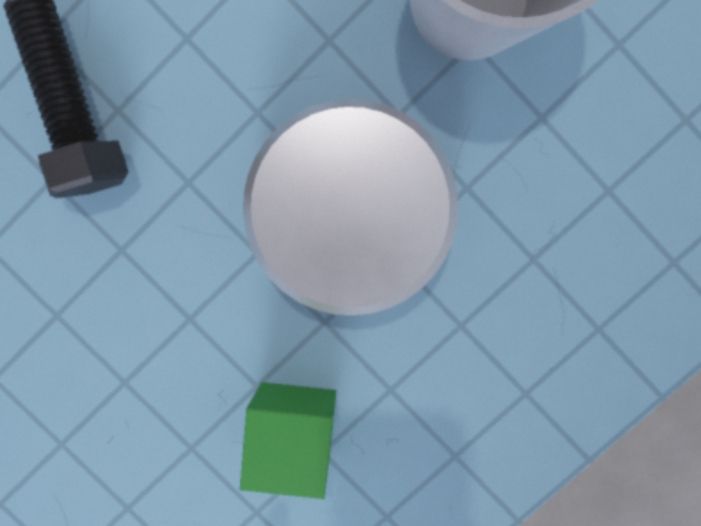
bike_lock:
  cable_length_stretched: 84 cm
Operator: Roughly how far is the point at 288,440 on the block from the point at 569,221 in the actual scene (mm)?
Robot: Approximately 155 mm
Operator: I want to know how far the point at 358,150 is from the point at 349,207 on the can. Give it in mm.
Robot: Approximately 22 mm
